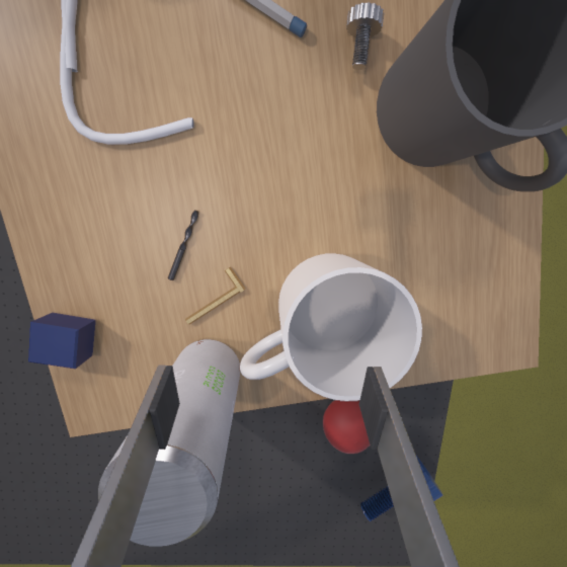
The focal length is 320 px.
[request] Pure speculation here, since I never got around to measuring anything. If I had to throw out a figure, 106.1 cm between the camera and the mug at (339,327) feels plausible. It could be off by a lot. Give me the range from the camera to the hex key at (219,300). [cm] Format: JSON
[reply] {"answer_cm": 25.7}
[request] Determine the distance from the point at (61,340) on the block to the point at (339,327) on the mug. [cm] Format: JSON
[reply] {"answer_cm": 21.1}
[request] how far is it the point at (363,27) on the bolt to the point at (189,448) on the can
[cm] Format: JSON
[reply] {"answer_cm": 27}
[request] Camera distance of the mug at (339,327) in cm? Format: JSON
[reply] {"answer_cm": 26.7}
